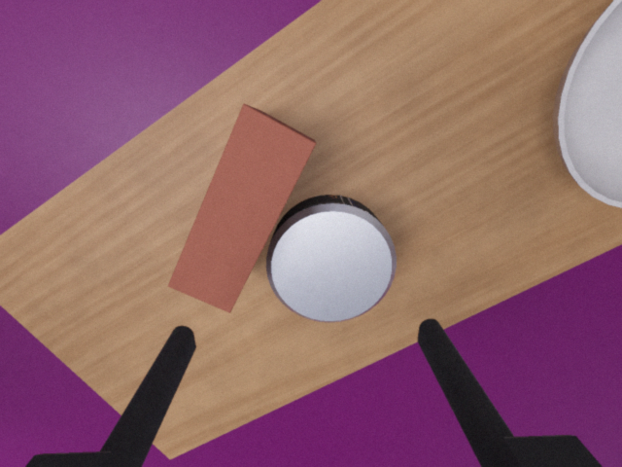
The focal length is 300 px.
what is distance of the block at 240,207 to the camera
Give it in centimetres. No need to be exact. 16
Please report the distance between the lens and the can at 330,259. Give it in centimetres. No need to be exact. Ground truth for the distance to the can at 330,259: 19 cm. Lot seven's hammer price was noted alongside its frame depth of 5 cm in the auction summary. 19
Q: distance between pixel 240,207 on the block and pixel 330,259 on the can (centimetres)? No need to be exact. 7
